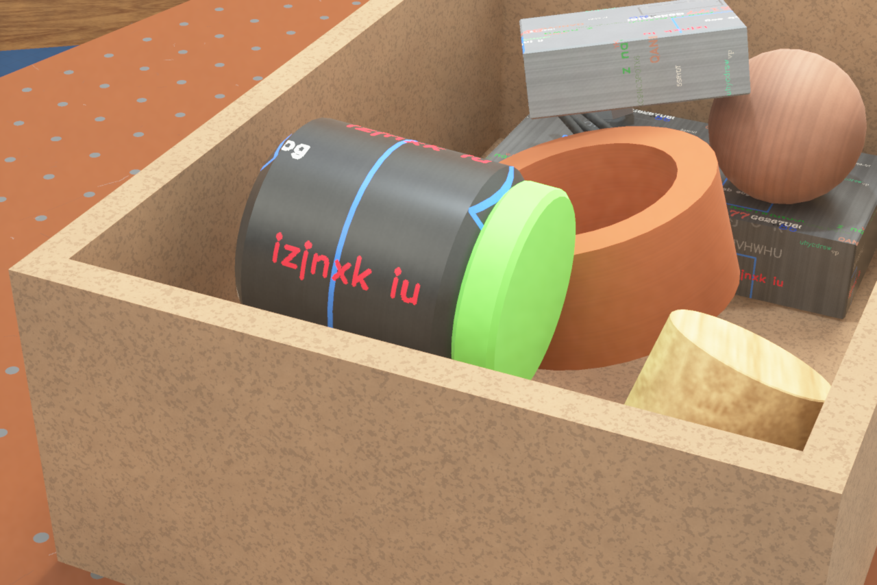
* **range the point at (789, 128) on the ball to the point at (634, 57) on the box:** 2.9 in
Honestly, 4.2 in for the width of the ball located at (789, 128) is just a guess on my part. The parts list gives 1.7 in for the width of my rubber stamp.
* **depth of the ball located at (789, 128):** 25.4 in
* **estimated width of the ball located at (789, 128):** 2.6 in
